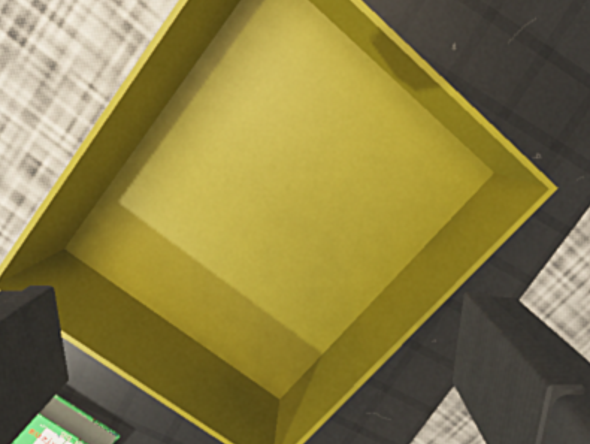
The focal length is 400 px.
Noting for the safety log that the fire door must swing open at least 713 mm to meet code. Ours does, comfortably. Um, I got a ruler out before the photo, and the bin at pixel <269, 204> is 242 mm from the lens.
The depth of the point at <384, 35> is 167 mm.
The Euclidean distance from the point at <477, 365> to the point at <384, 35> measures 135 mm.
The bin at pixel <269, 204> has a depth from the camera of 242 mm.
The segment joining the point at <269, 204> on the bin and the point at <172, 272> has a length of 76 mm.
